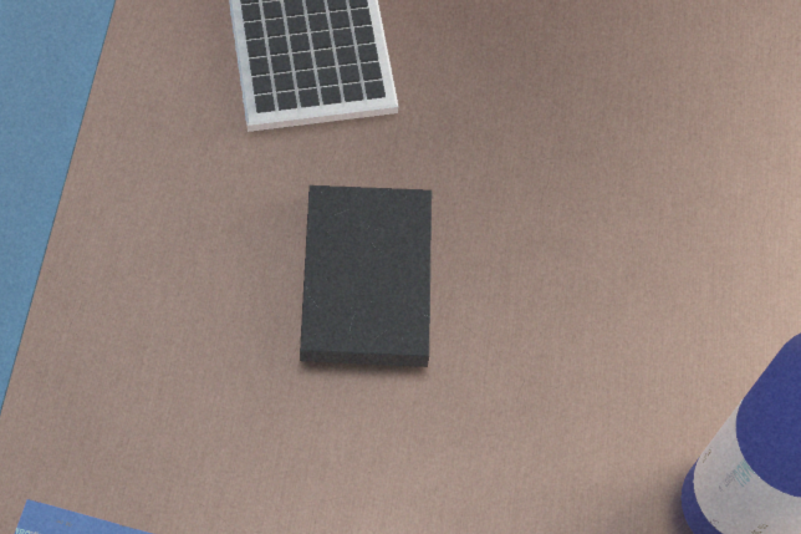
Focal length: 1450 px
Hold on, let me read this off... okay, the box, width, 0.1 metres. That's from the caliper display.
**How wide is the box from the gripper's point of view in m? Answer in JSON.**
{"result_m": 0.1}

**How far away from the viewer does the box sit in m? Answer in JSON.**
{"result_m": 1.155}

